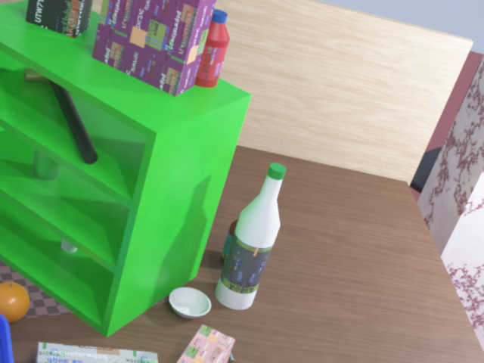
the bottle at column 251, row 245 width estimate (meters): 0.07
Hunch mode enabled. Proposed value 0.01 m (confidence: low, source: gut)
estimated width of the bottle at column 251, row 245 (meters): 0.07
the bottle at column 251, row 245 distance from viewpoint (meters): 1.45
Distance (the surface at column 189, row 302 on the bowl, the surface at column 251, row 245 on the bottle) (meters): 0.17
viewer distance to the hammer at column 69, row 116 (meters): 1.37
